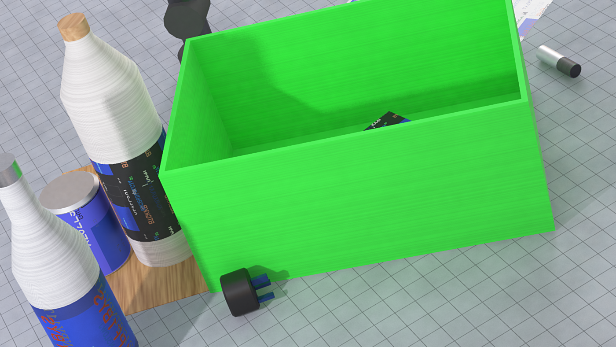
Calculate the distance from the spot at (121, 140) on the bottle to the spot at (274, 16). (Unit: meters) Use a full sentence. The vector from the spot at (121, 140) on the bottle to the spot at (274, 16) has a length of 0.54 meters.
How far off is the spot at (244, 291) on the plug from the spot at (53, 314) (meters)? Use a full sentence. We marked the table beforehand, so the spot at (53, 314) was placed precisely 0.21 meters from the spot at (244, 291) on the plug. Measured point to point, the spot at (244, 291) on the plug and the spot at (53, 314) are 0.21 meters apart.
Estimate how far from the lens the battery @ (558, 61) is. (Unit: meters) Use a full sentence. The battery @ (558, 61) has a depth from the camera of 1.53 meters.
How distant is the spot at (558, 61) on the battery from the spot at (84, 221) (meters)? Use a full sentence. Between the spot at (558, 61) on the battery and the spot at (84, 221), the distance is 0.59 meters.
